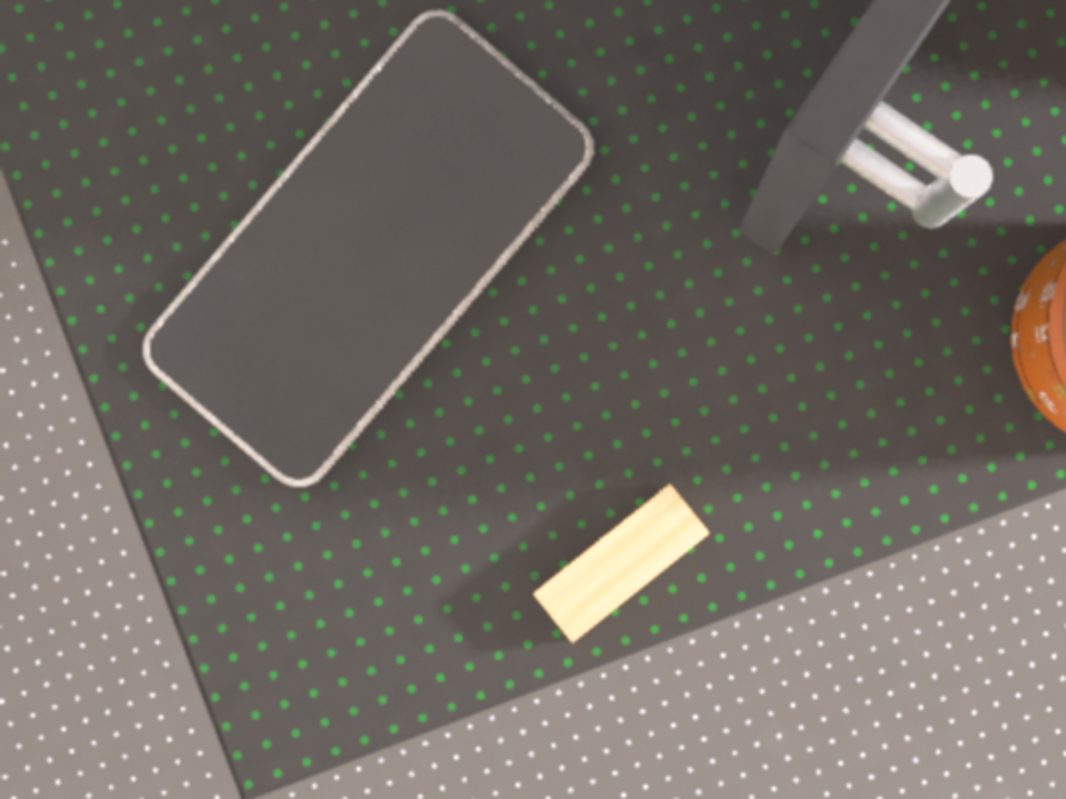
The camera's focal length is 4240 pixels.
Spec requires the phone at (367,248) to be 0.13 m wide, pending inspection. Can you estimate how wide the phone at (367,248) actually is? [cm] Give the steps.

Distance from the camera: about 137.0 cm
Endpoints: (283, 176), (453, 321)
Size in the image = sqrt((453 - 283)^2 + (321 - 176)^2) = 223 px
Real size = distance from the camera * size in the image / focal length = 137.0 * 223 / 4240 = 7.2 cm
